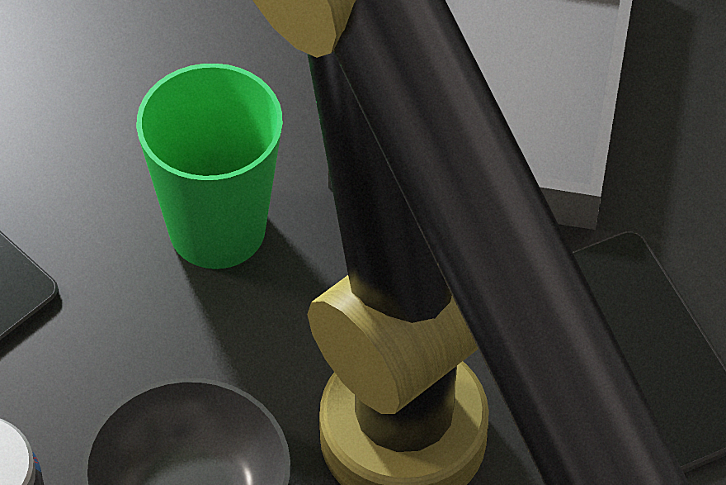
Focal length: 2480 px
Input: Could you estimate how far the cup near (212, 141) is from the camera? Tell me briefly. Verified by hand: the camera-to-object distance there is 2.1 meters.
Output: Depth: 2.1 meters.
